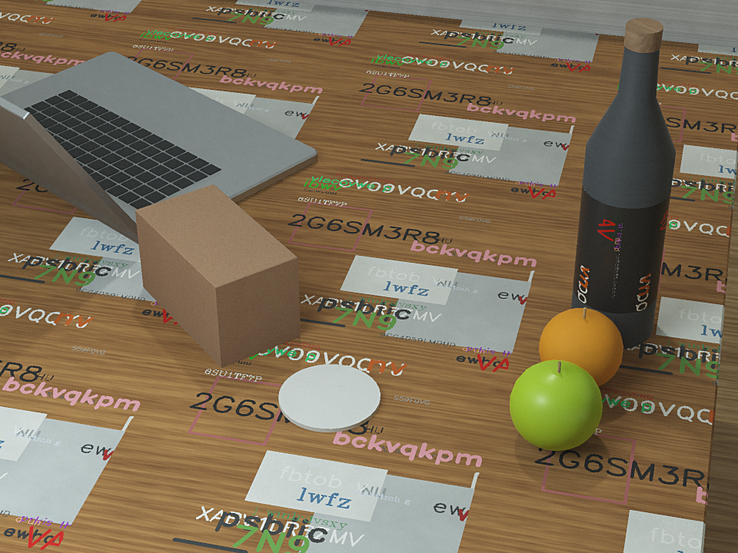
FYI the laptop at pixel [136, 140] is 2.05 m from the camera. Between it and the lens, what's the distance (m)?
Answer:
According to the information above, 2.05 m.
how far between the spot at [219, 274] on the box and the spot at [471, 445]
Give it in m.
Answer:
0.33 m
